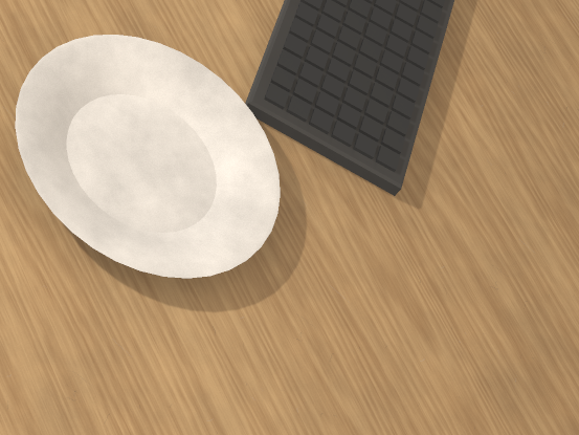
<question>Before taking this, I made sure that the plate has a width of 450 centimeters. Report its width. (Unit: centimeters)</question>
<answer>About 20 centimeters, going by the photo. Is 450 centimeters a typo?</answer>
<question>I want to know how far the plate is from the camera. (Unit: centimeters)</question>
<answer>141 centimeters.</answer>
